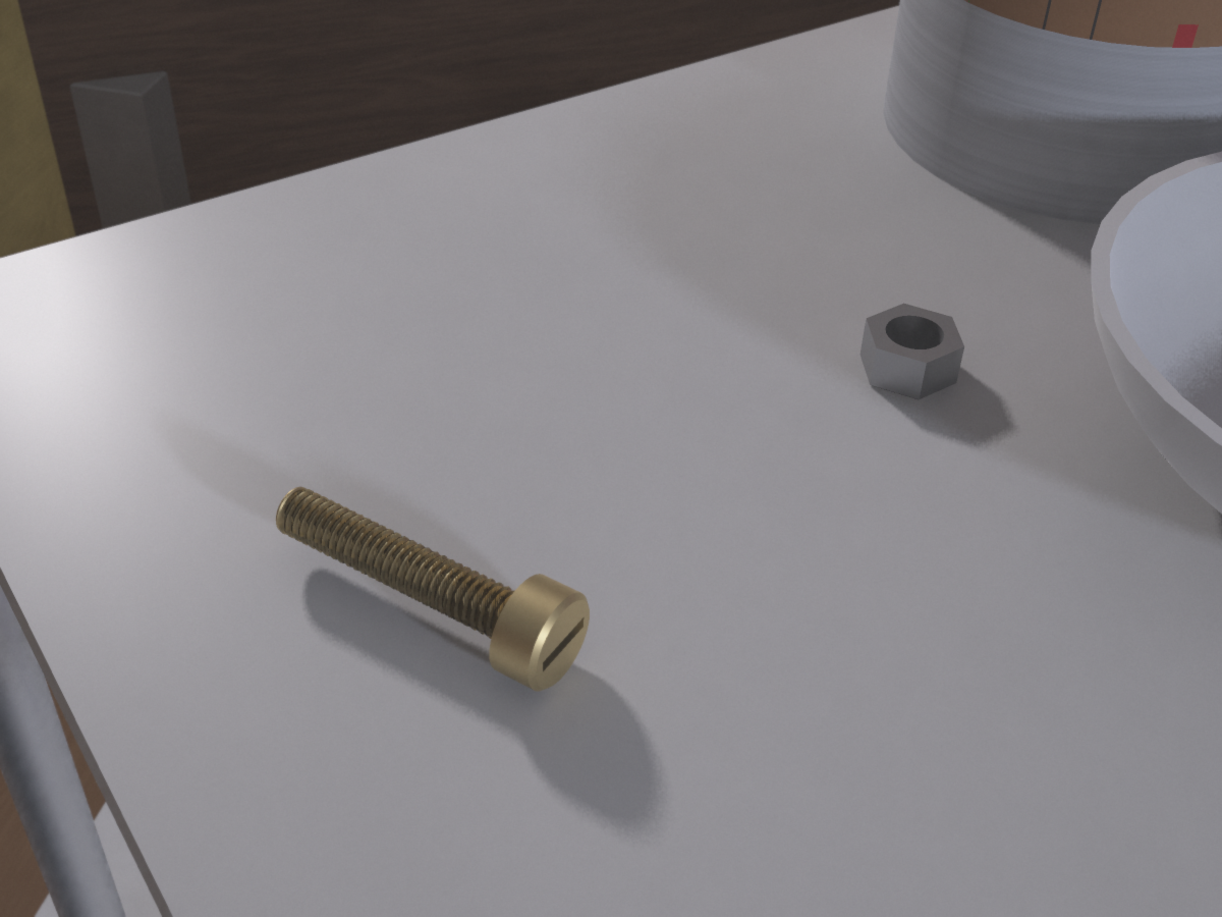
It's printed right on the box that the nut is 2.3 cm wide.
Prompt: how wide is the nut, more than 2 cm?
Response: yes

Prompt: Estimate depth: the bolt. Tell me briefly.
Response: It's 26.2 cm away.

